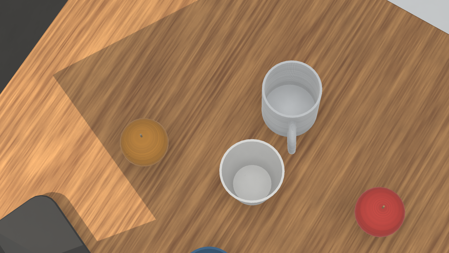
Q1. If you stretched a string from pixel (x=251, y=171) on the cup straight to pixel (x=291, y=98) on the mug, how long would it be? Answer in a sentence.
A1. Measured point to point, pixel (x=251, y=171) on the cup and pixel (x=291, y=98) on the mug are 0.12 m apart.

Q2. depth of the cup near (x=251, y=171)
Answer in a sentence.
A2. The camera sees the cup near (x=251, y=171) at a depth of 1.25 m.

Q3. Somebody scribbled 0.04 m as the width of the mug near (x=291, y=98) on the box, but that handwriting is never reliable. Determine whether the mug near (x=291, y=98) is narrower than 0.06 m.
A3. no

